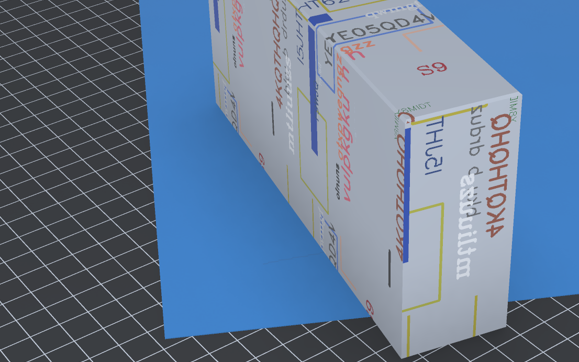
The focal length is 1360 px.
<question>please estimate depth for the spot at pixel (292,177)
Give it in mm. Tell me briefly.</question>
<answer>Approximately 473 millimetres.</answer>
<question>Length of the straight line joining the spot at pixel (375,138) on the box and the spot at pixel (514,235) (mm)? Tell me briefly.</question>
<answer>Estimated: 96 millimetres.</answer>
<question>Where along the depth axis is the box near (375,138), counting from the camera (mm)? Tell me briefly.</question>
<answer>Its depth is about 390 millimetres.</answer>
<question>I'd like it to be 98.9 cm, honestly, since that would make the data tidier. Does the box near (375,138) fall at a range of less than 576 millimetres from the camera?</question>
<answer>Yes</answer>
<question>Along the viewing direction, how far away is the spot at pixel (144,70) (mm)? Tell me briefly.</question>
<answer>569 millimetres.</answer>
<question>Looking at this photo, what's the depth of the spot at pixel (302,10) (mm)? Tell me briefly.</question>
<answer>It's about 423 millimetres away.</answer>
